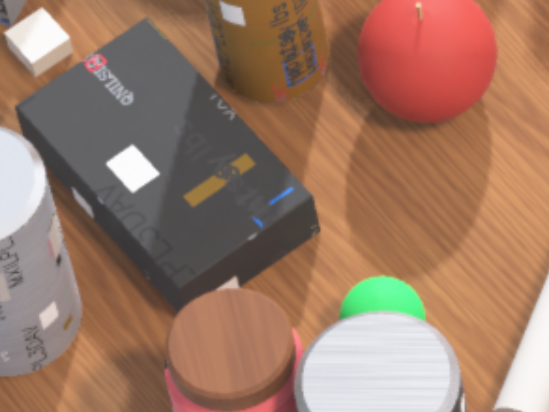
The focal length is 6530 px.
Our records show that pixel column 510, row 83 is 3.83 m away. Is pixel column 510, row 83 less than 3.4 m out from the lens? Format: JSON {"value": false}
